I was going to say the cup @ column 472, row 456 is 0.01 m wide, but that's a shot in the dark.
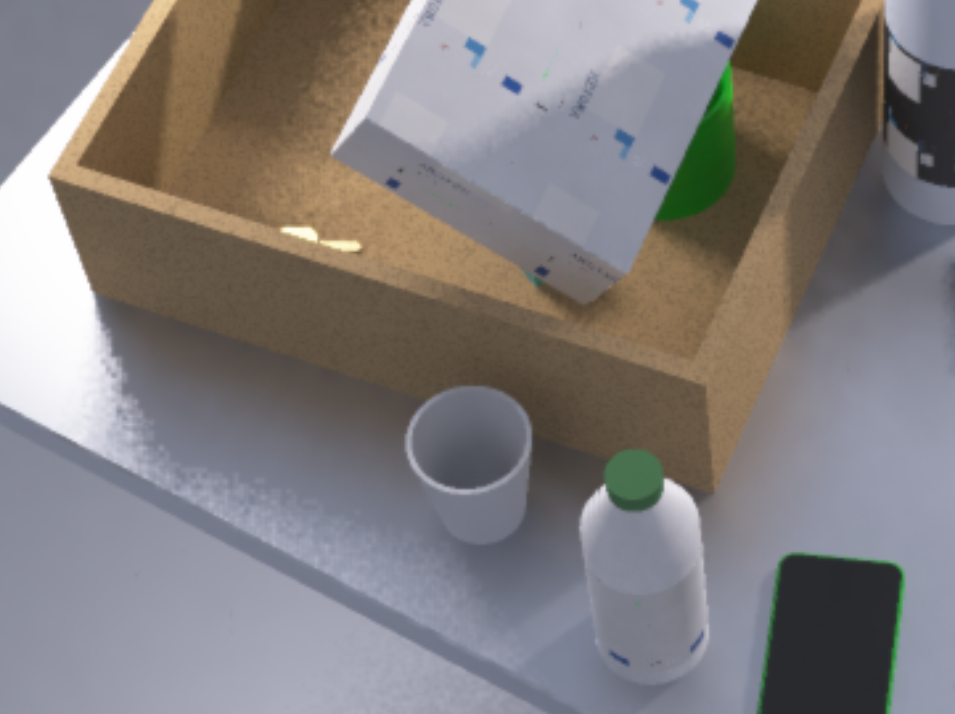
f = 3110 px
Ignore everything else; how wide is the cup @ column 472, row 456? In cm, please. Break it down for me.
Distance from the camera ≈ 176.3 cm
Endpoints: (414, 465), (527, 465)
Apparent span = 527 - 414 = 113 px
True span = distance from the camera · apparent span / focal length = 176.3 · 113 / 3110 = 6.4 cm
